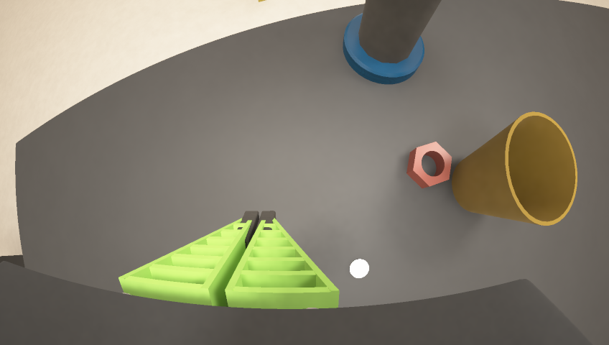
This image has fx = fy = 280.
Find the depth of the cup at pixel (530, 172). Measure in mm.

208

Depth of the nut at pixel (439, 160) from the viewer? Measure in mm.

259

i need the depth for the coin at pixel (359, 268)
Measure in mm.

255

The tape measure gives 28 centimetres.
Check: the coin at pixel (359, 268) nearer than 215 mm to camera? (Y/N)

N

